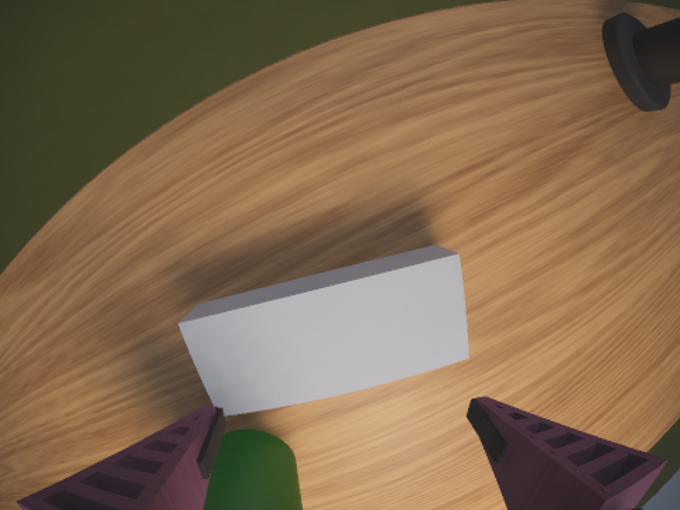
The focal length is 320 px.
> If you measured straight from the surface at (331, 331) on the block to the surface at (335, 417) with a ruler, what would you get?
8 centimetres.
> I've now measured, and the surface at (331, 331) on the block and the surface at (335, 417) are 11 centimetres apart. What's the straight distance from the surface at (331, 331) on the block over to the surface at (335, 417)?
11 centimetres.
